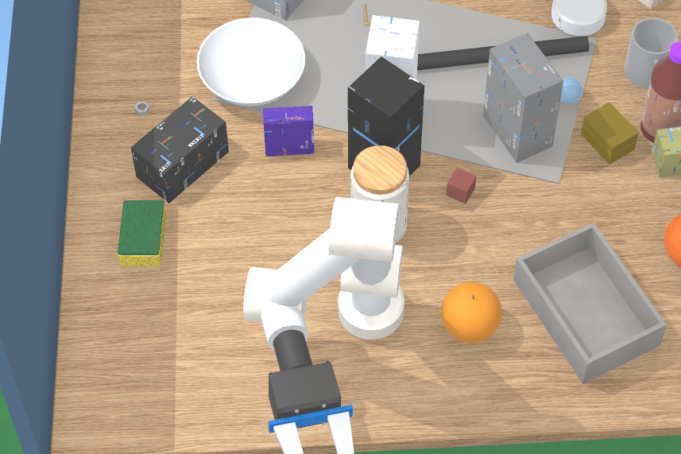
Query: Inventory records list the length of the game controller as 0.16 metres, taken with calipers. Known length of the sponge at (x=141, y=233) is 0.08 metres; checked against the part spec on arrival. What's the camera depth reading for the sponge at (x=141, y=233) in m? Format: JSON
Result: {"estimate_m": 2.03}
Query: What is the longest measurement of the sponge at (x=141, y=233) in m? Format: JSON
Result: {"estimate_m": 0.08}
